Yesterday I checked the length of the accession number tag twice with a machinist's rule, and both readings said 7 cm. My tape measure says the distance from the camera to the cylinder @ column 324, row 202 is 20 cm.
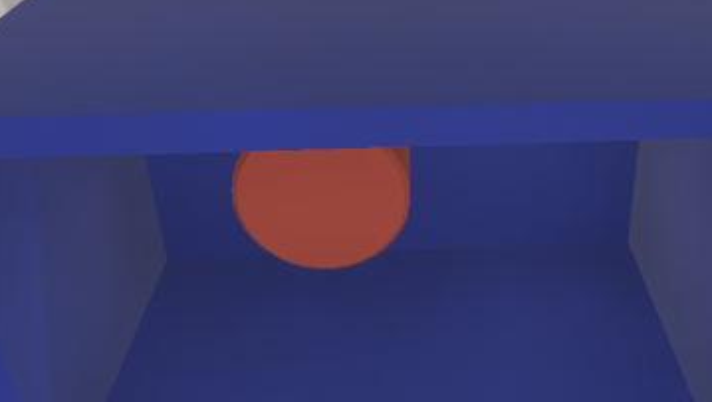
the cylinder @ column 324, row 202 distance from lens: 20 cm
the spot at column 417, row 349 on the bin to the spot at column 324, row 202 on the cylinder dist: 5 cm
